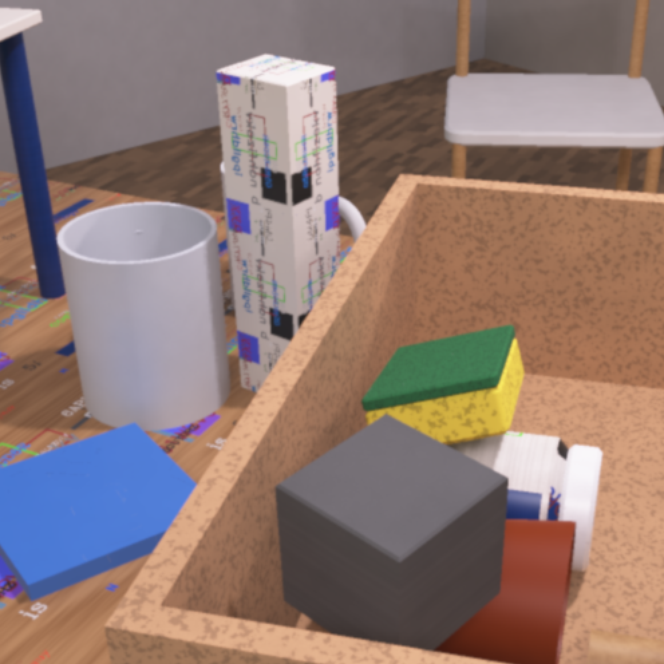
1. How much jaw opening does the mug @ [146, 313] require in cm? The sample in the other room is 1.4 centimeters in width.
8.5
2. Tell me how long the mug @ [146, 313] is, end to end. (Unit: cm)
13.6
